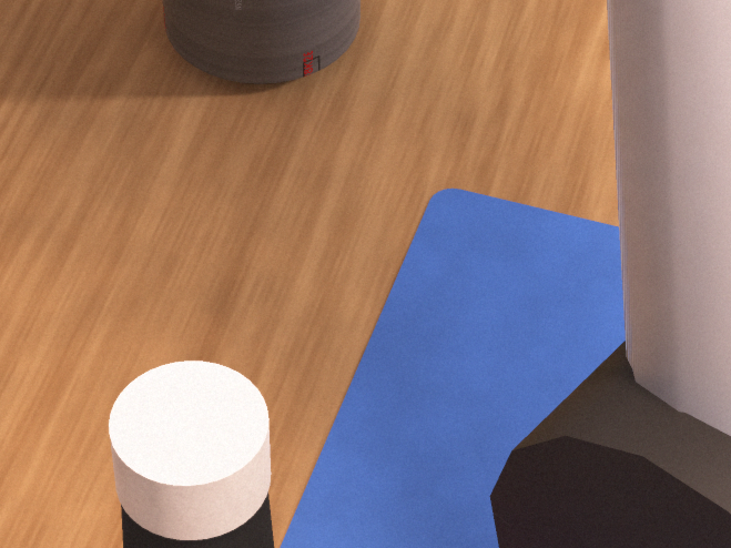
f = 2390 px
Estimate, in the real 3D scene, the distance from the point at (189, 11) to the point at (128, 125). The point at (189, 11) and the point at (128, 125) are 5.1 cm apart.
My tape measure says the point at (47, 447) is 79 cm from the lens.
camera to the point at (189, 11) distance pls The camera sees the point at (189, 11) at a depth of 88.6 cm.
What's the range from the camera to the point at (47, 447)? Seen from the camera, the point at (47, 447) lies at a depth of 79 cm.
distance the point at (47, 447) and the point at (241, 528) As the crow flies, the point at (47, 447) to the point at (241, 528) is 36.3 cm.
